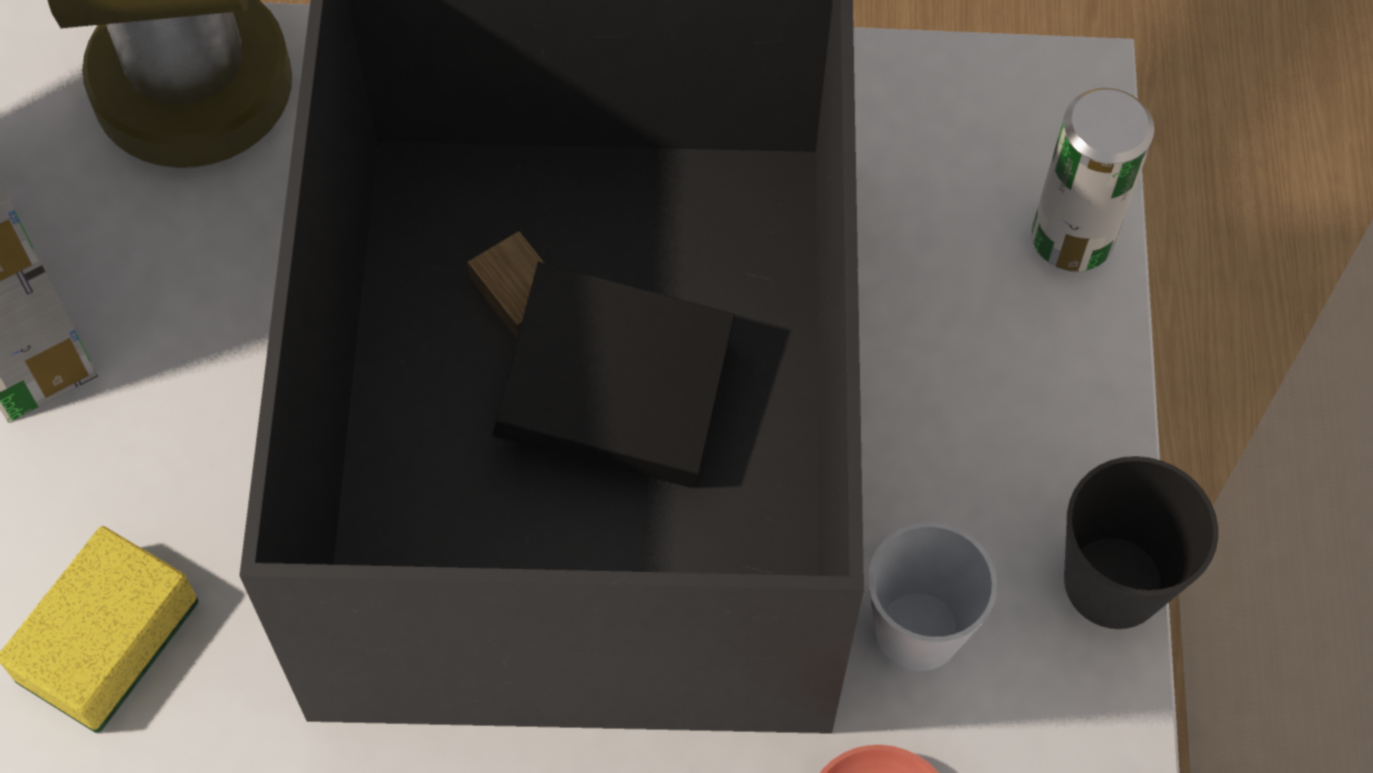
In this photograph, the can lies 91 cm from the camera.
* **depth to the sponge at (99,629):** 87 cm
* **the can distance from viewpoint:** 91 cm
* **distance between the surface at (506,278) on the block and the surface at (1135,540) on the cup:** 30 cm
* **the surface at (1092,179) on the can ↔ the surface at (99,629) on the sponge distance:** 45 cm
